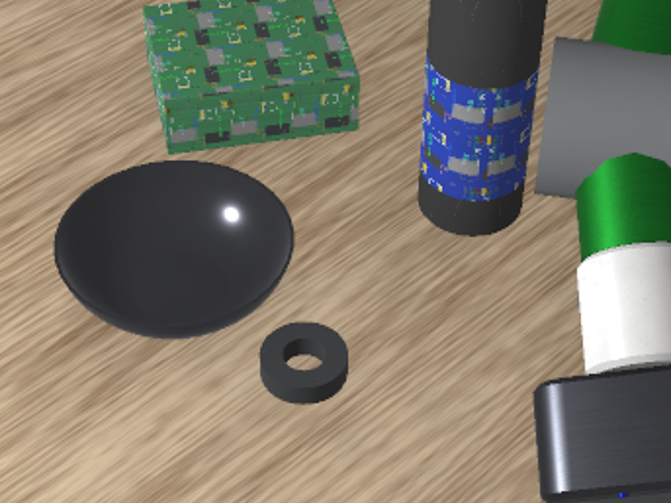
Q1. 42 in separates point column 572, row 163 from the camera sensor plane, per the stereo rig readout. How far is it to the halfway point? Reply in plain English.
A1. Going by the figure you gave, it's 21 in.

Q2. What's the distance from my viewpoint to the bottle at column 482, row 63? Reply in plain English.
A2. The depth is 64.5 in.

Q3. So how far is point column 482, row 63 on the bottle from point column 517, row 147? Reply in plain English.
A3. Straight line: 5.3 in.

